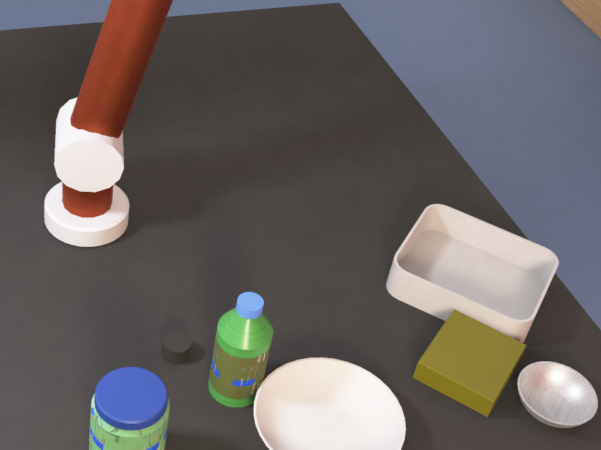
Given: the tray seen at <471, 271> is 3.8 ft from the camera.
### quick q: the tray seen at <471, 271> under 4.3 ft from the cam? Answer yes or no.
yes

